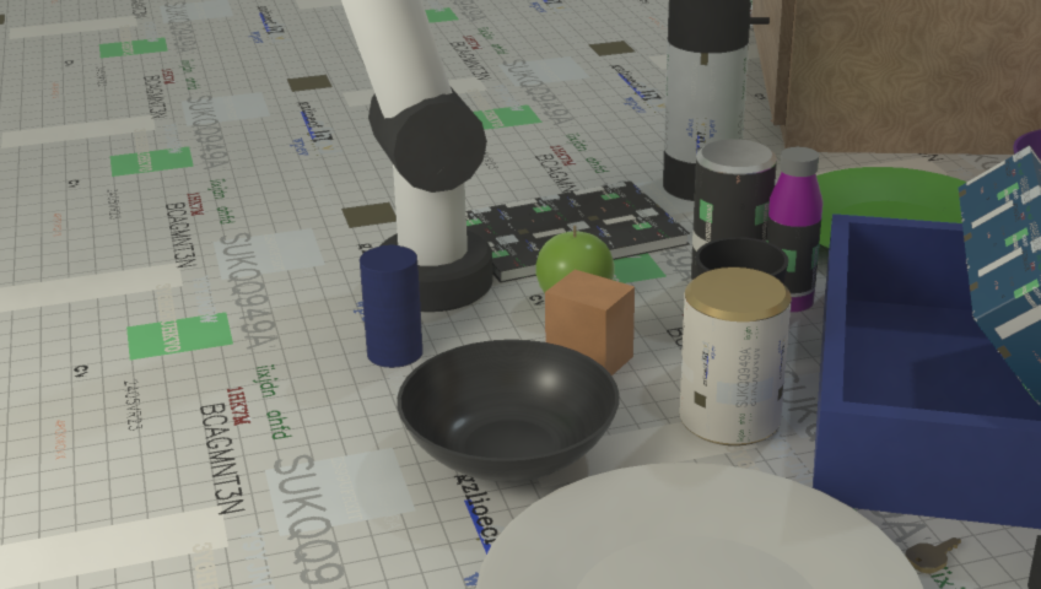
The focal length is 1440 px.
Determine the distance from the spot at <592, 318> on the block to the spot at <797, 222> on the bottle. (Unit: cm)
19.7 cm
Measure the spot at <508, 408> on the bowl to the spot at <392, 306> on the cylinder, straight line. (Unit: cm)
12.3 cm
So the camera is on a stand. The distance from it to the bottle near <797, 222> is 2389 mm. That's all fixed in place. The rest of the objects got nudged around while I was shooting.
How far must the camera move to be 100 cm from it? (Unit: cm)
138.9 cm
